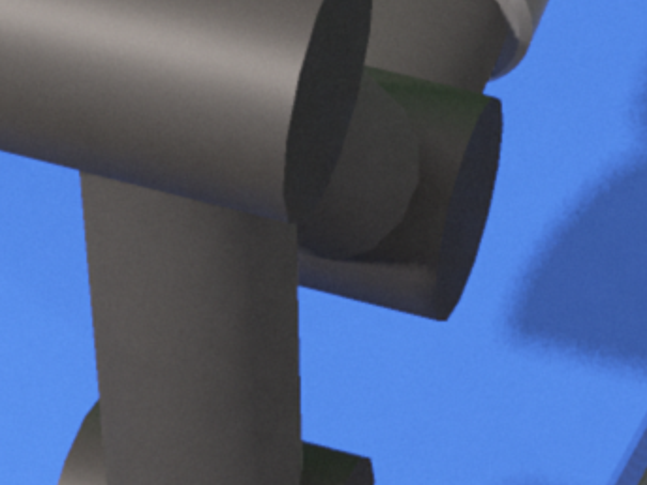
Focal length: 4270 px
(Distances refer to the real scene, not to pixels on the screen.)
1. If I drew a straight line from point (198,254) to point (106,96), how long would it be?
6 cm.
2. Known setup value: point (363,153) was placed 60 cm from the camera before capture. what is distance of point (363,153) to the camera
60 cm.
